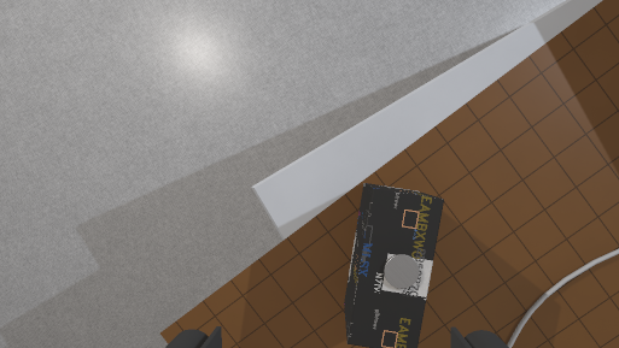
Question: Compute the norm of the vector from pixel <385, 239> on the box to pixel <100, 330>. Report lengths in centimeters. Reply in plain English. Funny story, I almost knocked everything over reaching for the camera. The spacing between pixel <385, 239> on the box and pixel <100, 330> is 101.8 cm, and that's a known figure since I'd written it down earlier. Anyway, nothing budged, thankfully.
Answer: 101.8 cm

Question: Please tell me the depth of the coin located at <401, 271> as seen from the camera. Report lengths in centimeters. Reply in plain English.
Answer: Depth: 19 cm.

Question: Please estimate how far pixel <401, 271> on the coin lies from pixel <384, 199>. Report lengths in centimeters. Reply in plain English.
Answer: It comes to 4.1 cm.

